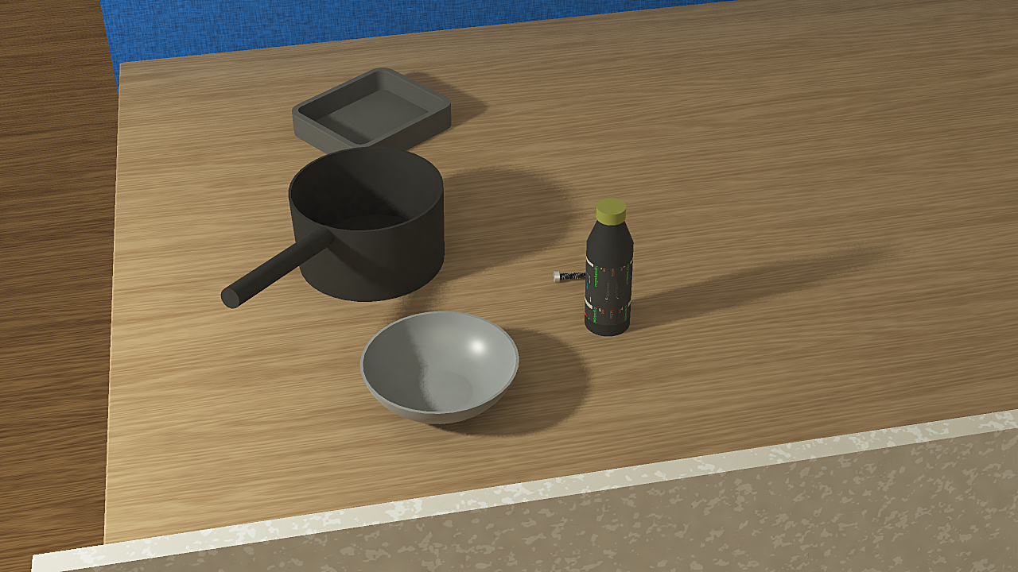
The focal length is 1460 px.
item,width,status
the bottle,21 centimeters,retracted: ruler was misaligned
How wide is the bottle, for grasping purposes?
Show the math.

Depth ≈ 149.6 cm
Endpoints: (586, 266), (631, 267)
Size in the image = √((631 - 586)² + (267 - 266)²) = 45 px
True size = depth × size in the image / focal length = 149.6 × 45 / 1460 = 4.6 cm
